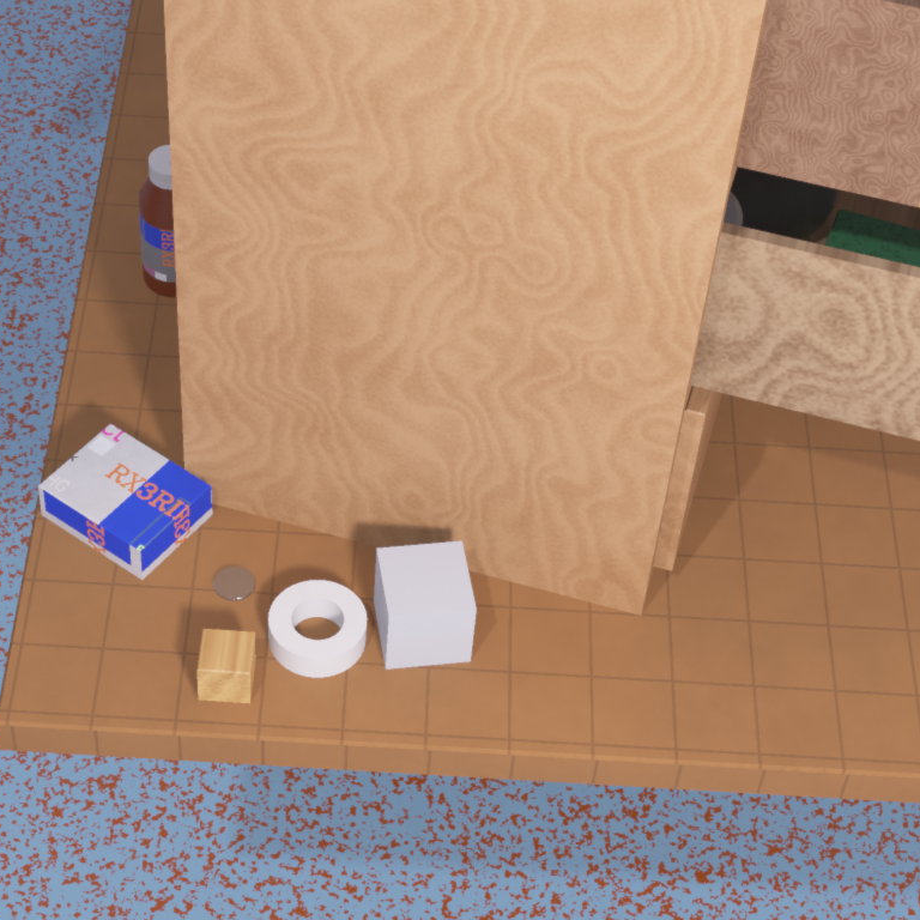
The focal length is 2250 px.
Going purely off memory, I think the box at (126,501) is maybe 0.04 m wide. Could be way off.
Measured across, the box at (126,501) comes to 0.09 m.
